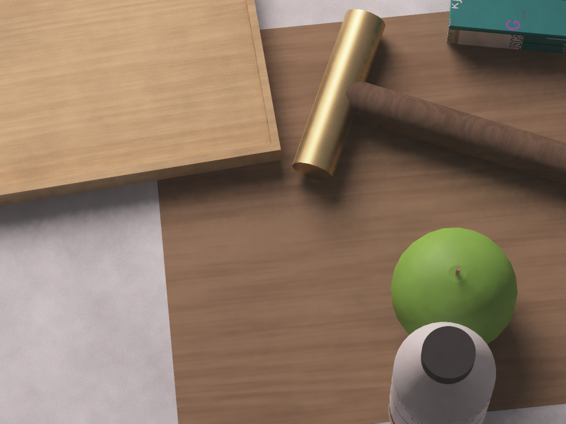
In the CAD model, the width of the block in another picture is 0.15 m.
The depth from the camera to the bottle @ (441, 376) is 1.22 m.
